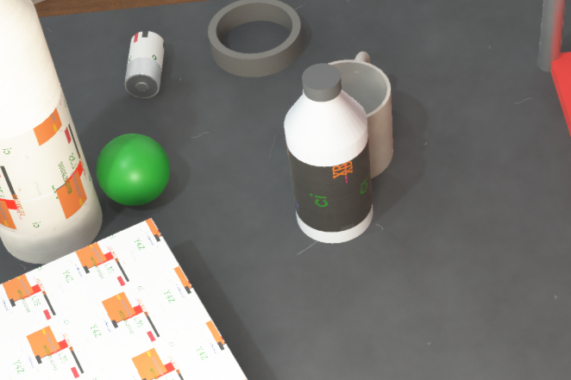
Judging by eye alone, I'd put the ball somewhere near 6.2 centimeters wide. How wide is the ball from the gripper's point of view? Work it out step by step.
Depth ≈ 101.4 cm
Edge pixels: (97, 169), (169, 169)
Apparent size = 169 − 97 = 72 px
Focal length ≈ 1180 px
True size = depth × apparent size / focal length = 101.4 × 72 / 1180 = 6.2 cm
